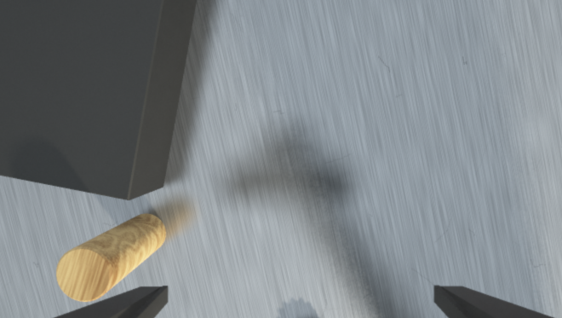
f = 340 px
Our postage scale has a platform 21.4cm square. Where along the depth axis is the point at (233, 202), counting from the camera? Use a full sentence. The scene depth at the point at (233, 202) is 22.6cm.
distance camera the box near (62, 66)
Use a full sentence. Measured from the camera, the box near (62, 66) is 17.3cm away.
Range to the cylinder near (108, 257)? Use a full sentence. The distance between the lens and the cylinder near (108, 257) is 15.9cm.
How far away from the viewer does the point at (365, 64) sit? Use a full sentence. The distance from the camera to the point at (365, 64) is 21.9cm.
